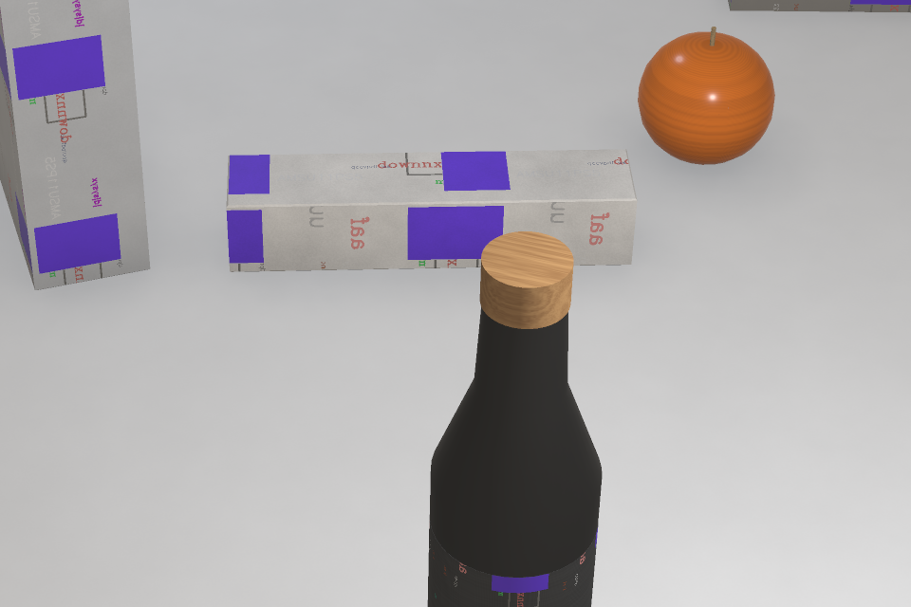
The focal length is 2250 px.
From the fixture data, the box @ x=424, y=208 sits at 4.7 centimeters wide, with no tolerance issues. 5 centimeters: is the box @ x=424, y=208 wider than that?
No.
